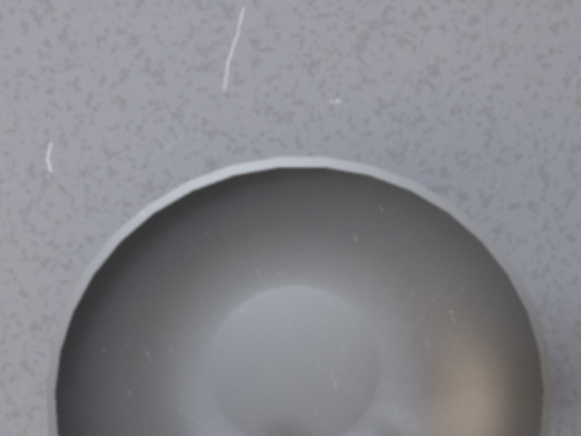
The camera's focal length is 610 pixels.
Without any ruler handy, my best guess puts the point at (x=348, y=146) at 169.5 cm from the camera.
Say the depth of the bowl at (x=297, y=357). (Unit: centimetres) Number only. 24
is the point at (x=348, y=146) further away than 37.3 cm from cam nope
